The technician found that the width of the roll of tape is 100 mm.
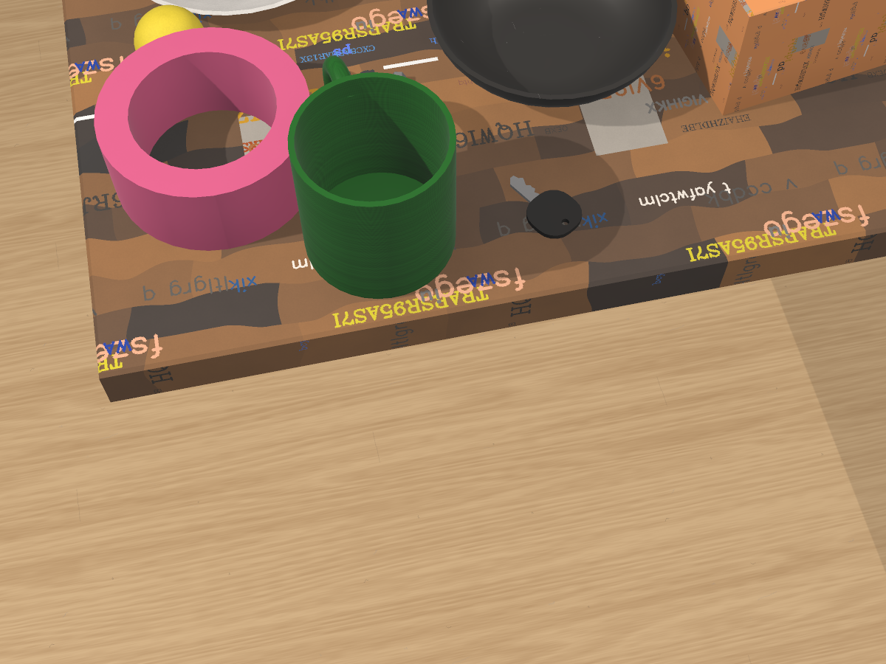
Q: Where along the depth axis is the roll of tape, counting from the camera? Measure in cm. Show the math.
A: Real size: about 10.0 cm (as stated)
Edge pixels: (94, 127), (287, 146)
Size in the image = sqrt((287 - 94)^2 + (146 - 127)^2) = 194 px
Focal length: about 1360 px
Distance = focal length * real size / size in the image = 1360 * 10.0 / 194 = 70.1 cm
